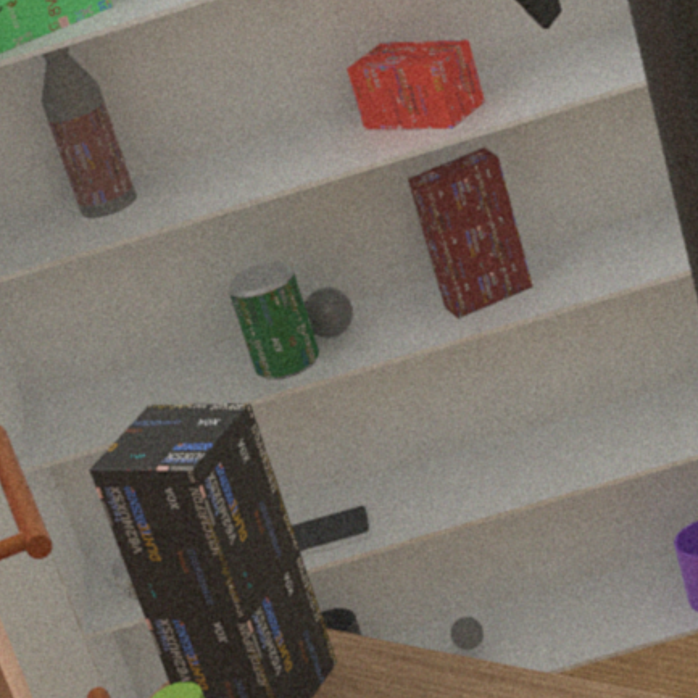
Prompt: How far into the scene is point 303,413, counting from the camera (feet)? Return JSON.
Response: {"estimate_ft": 9.1}

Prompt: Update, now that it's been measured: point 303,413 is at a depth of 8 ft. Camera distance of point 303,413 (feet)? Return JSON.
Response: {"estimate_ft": 8}

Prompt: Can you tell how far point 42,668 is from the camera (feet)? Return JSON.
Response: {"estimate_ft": 6.8}

